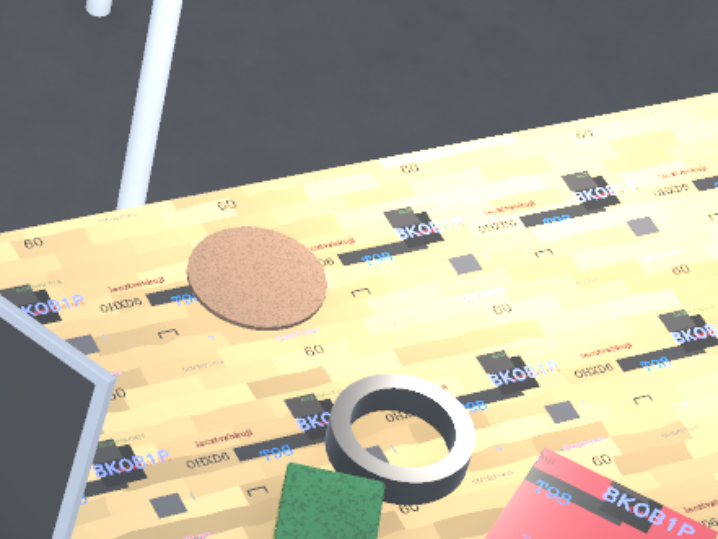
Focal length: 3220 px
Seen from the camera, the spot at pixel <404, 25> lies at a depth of 3.7 meters.
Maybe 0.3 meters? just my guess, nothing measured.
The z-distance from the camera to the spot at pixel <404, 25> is 3.7 meters.
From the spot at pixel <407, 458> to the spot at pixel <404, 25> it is 1.5 meters.
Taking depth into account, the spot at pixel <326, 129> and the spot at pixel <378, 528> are 1.4 meters apart.
